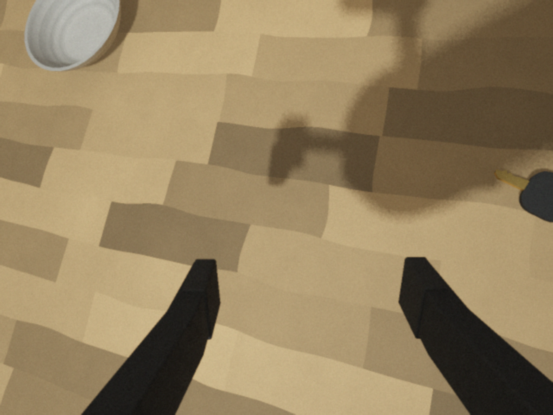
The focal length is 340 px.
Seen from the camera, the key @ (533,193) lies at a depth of 202 millimetres.
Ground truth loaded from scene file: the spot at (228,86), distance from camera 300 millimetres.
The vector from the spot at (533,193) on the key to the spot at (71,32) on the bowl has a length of 436 millimetres.
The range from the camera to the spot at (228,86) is 300 millimetres.
